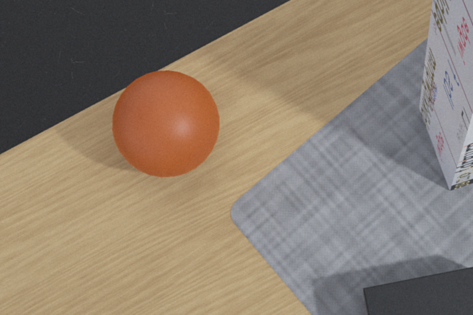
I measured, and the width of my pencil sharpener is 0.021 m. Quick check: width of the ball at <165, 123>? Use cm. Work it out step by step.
Distance ≈ 67.1 cm
Opposite edges: (112, 123), (219, 123)
Size in pixels = 219 - 112 = 107 px
Focal length ≈ 1100 px
Actual size = distance * size in pixels / focal length = 67.1 * 107 / 1100 = 6.5 cm
